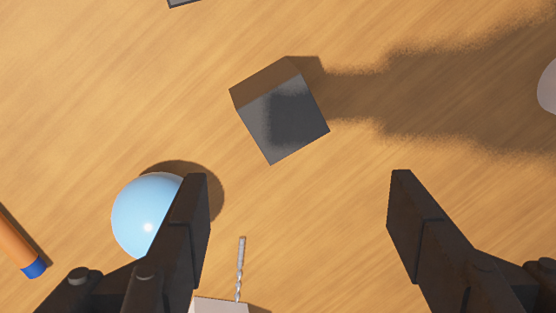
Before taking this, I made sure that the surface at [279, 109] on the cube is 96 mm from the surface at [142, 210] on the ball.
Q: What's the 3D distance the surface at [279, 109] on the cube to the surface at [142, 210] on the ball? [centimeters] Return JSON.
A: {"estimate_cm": 9.6}
